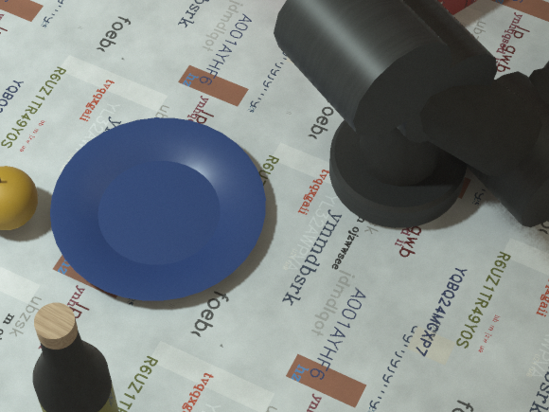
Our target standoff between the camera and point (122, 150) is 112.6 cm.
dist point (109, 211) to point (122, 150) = 6.8 cm
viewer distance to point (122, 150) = 135.1 cm
